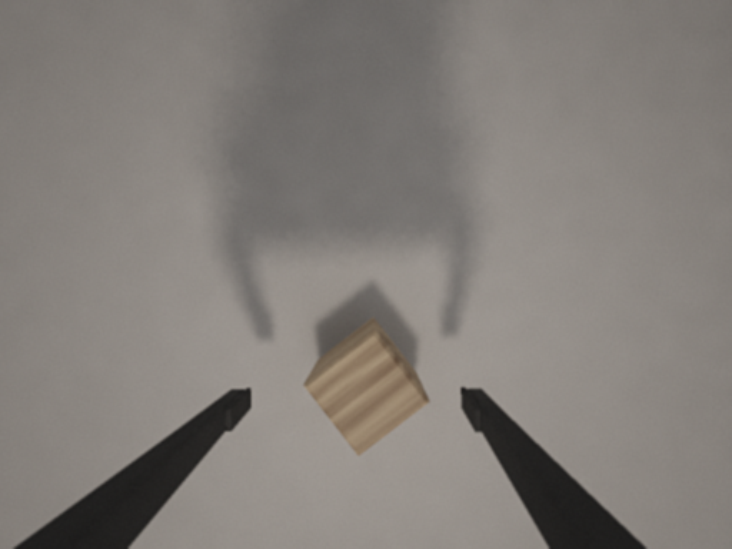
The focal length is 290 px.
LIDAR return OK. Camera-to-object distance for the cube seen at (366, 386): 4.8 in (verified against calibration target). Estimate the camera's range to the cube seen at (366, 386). 4.8 in.
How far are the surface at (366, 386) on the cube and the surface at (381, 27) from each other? 7.2 in.
